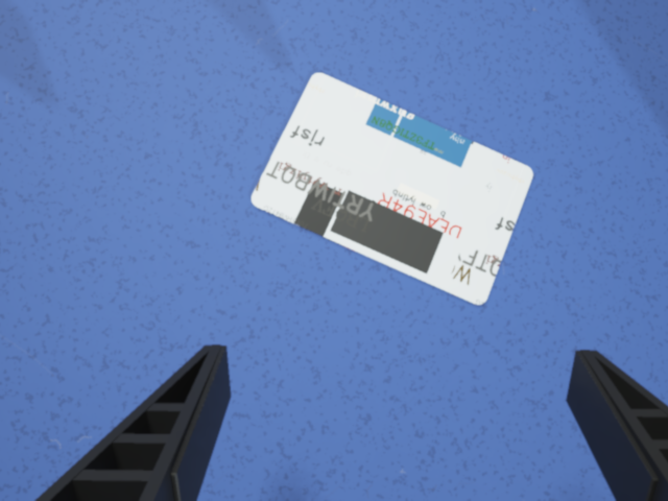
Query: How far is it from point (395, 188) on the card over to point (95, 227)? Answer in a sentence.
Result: It comes to 9.8 centimetres.
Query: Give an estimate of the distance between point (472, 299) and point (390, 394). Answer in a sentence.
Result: It's about 4.2 centimetres.
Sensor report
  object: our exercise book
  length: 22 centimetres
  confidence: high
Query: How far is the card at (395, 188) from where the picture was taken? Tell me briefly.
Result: 19.9 centimetres, roughly.
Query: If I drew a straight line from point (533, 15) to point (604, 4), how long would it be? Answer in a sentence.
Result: I get 3 centimetres.
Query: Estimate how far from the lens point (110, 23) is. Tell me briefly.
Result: 20.6 centimetres or so.
